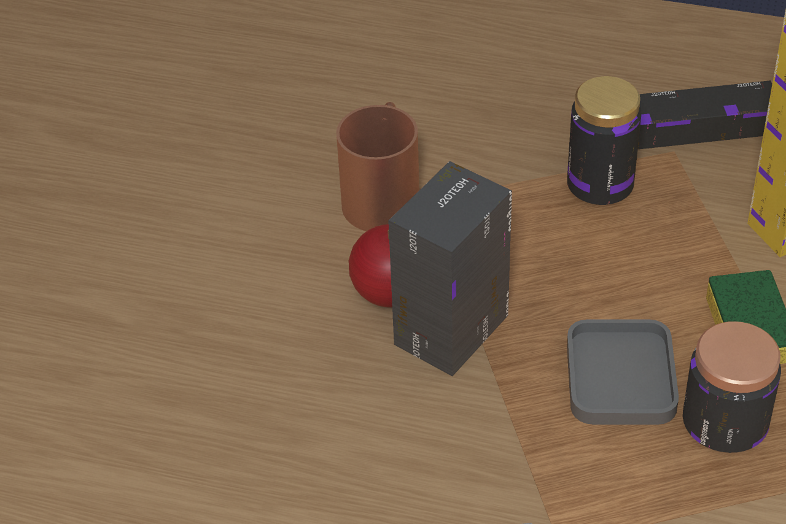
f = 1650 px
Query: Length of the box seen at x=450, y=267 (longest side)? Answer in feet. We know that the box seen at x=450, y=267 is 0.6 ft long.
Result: 0.6 ft
